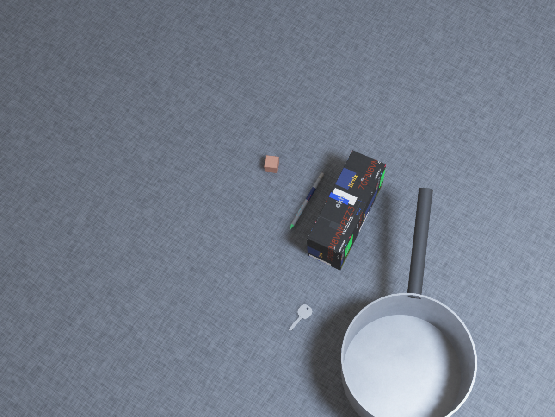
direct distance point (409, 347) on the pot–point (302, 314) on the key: 0.18 metres
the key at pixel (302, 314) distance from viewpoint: 1.37 metres
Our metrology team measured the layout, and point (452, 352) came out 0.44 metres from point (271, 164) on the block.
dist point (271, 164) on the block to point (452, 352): 0.44 metres
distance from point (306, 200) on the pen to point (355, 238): 0.11 metres
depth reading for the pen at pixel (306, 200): 1.44 metres
